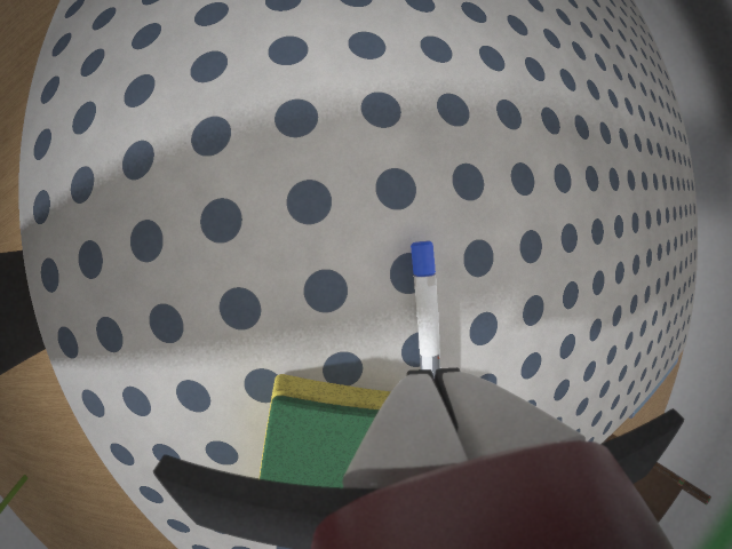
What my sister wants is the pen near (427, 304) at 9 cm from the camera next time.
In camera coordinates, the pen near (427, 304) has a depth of 12 cm.
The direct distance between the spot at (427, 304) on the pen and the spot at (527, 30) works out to 20 cm.
